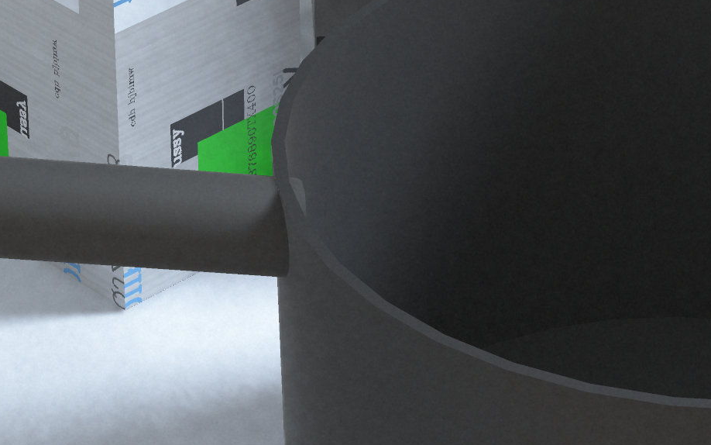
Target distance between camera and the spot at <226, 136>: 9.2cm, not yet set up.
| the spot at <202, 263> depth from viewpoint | 83.4cm |
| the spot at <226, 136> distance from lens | 99.9cm |
